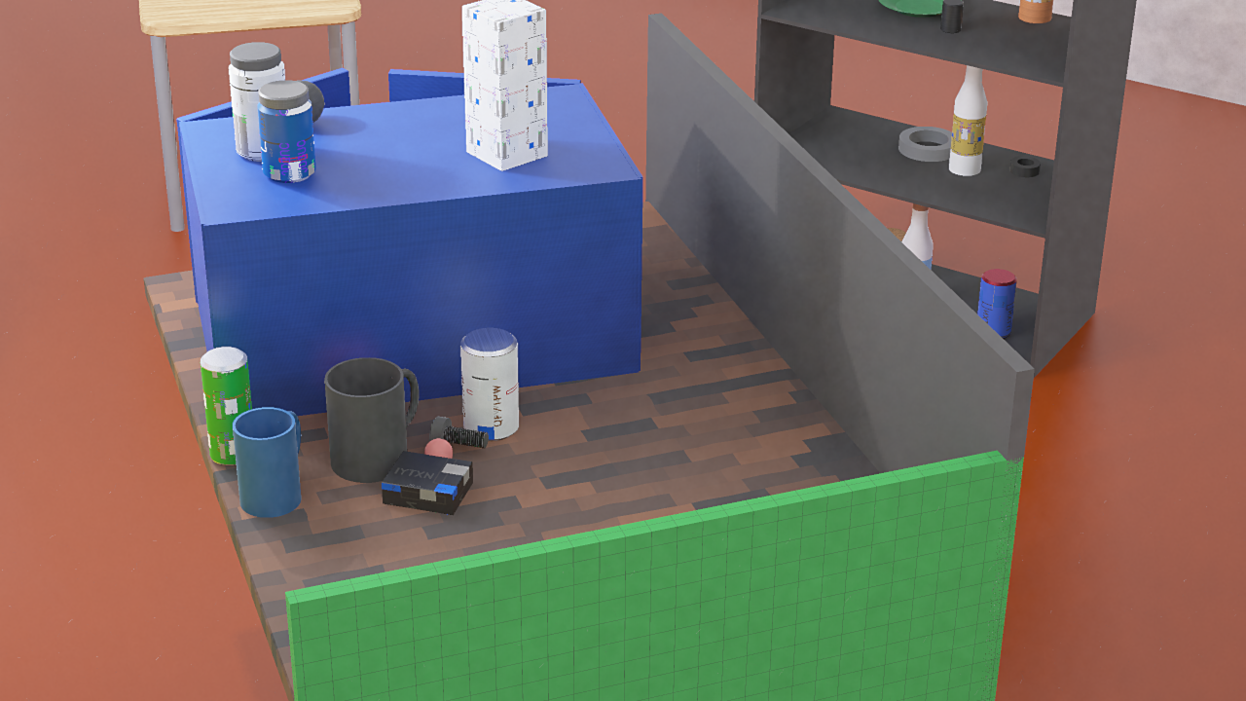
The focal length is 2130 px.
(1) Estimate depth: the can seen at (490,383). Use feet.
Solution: Around 8.2 ft.
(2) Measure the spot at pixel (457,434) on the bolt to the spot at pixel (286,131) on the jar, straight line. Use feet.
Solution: Around 1.3 ft.
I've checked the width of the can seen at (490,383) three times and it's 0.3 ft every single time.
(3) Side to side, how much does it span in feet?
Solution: 0.3 ft.
